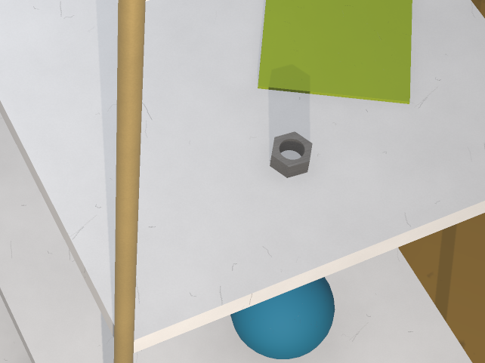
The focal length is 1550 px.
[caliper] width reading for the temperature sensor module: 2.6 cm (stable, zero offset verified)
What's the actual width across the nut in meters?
0.019 meters.
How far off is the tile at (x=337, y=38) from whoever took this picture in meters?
0.826 meters.
